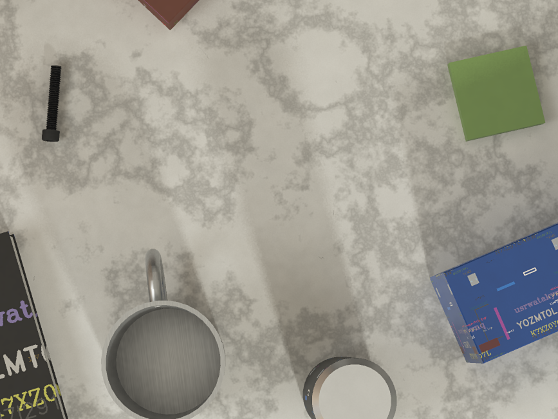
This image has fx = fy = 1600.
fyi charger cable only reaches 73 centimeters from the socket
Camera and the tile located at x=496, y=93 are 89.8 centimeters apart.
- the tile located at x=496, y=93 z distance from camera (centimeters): 89.8
